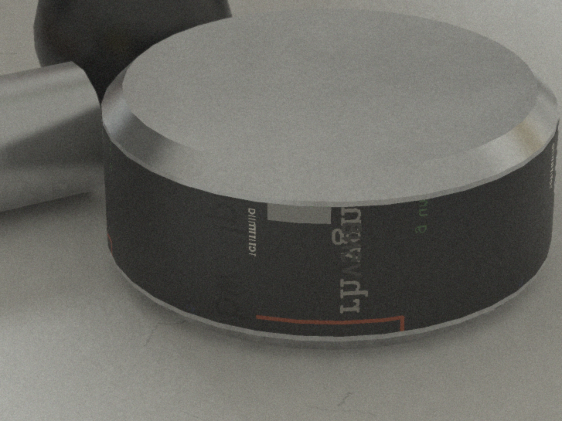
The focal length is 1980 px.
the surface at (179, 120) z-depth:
35.1 centimetres
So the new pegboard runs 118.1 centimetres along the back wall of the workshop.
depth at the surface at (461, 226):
33.9 centimetres
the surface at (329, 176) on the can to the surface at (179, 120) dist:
3.4 centimetres
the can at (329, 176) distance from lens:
33.2 centimetres
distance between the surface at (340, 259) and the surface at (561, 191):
8.5 centimetres
